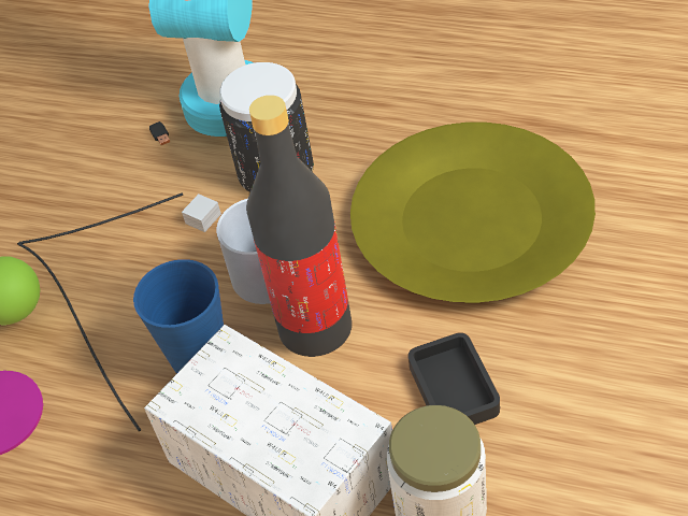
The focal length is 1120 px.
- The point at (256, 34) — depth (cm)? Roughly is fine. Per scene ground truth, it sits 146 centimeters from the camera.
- 146 centimeters.
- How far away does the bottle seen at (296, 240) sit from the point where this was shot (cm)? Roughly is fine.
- ~99 centimeters.
